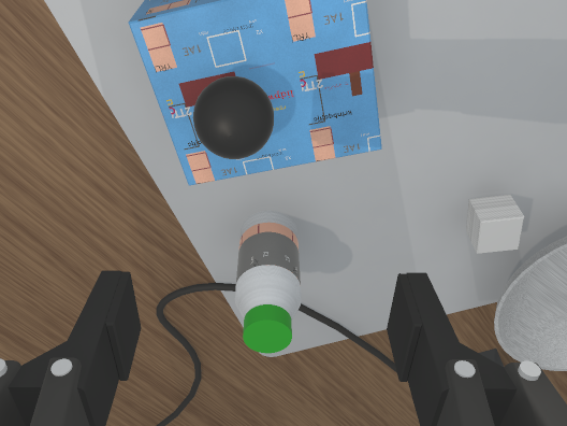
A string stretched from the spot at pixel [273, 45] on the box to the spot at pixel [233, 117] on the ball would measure 5 centimetres.
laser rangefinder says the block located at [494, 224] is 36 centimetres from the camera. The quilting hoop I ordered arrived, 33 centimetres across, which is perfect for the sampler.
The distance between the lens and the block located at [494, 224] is 36 centimetres.
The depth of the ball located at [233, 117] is 24 centimetres.
